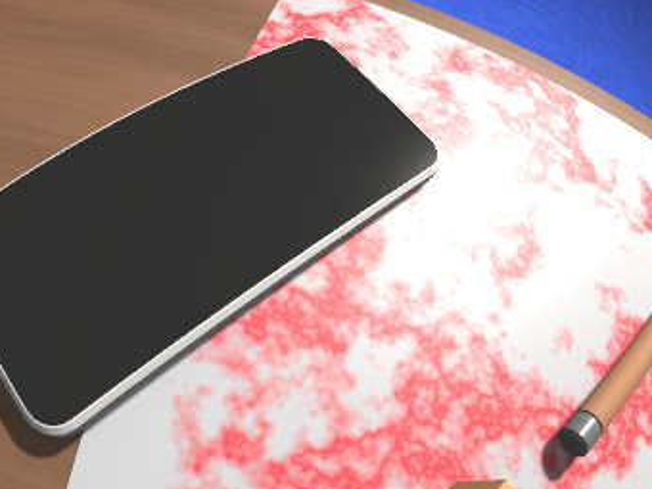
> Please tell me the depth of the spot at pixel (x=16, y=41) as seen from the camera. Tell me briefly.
15.4 centimeters or so.
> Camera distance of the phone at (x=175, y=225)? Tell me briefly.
I'd estimate 12.5 centimeters.
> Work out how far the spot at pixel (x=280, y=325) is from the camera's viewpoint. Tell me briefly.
Approximately 12.7 centimeters.
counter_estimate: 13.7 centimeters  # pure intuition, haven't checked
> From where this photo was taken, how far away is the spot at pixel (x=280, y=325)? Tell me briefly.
The depth is 12.7 centimeters.
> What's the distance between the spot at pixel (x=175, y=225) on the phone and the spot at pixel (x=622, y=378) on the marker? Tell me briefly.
About 14.2 centimeters apart.
